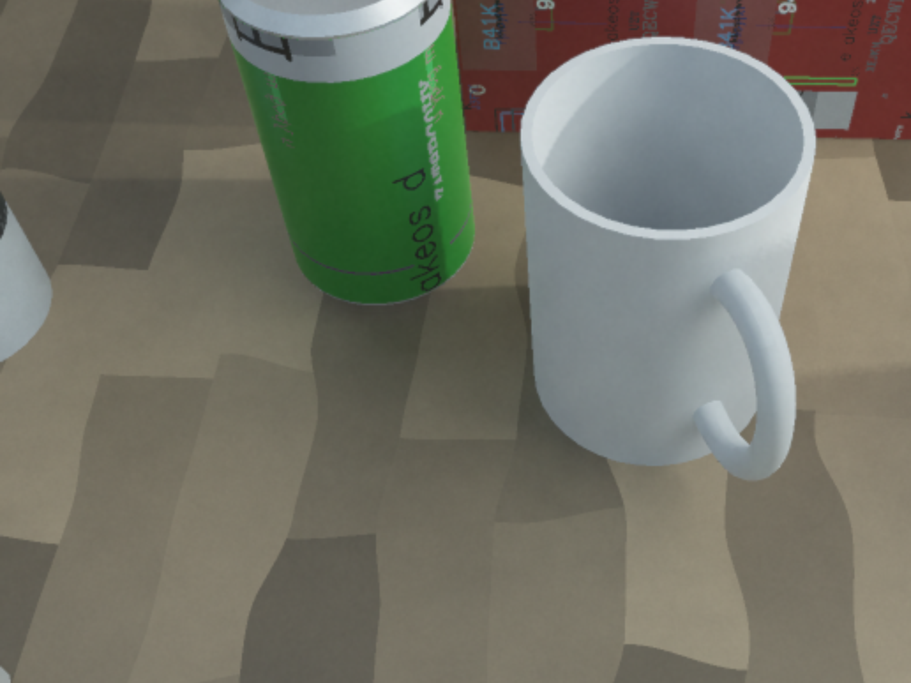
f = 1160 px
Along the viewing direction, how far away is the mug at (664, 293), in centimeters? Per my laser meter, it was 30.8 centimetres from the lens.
30.8
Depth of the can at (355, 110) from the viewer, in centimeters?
34.2
